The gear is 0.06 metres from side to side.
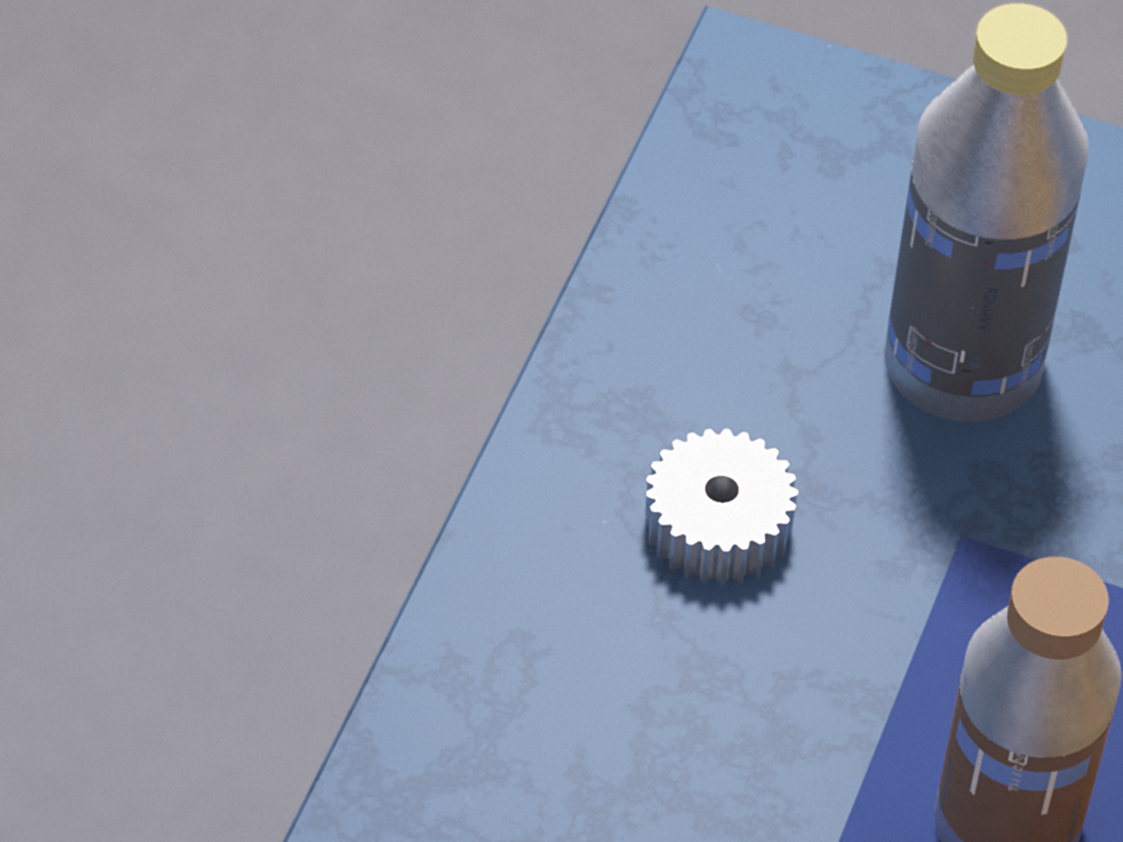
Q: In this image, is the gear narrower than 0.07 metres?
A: Yes.
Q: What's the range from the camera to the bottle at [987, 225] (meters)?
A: 1.4
